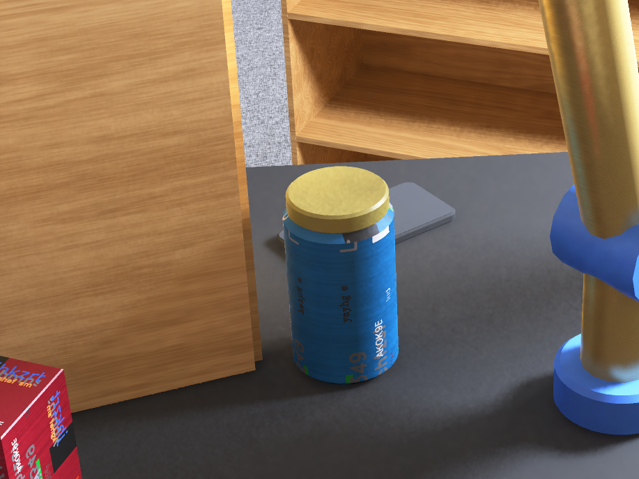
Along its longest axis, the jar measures 15.9 cm.
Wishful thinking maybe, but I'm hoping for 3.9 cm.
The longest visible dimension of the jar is 15.9 cm.
